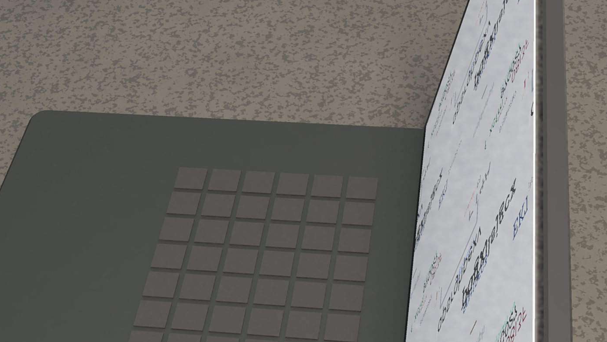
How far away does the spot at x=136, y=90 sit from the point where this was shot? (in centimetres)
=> About 74 cm.
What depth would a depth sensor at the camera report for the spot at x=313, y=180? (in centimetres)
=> About 65.8 cm from the camera.
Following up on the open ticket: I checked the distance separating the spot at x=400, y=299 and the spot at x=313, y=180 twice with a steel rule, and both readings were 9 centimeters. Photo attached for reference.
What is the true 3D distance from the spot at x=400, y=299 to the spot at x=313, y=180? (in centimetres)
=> Straight line: 9 cm.
